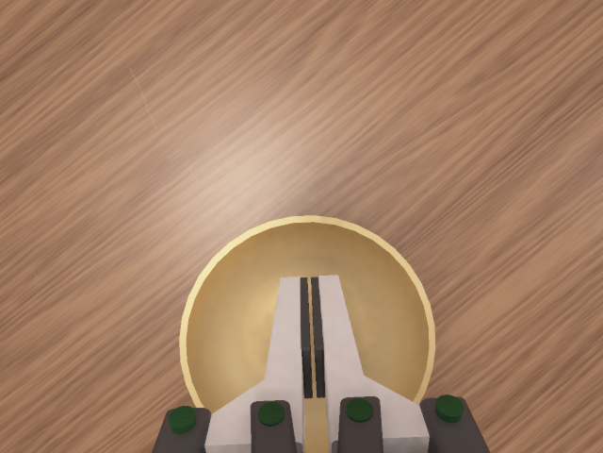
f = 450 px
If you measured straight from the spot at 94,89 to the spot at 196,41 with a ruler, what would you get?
The distance is about 5.7 centimeters.

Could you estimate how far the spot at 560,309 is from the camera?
Approximately 23.9 centimeters.

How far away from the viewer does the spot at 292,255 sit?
The camera is 22.5 centimeters from the spot at 292,255.

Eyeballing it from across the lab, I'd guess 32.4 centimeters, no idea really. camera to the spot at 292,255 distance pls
Roughly 22.5 centimeters.

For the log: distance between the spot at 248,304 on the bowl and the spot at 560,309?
Roughly 16.6 centimeters in a straight line.

